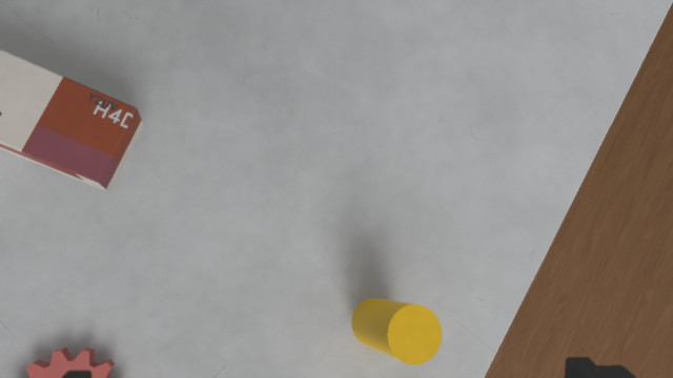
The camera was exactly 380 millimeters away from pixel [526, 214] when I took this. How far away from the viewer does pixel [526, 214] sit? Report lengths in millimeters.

380 millimeters

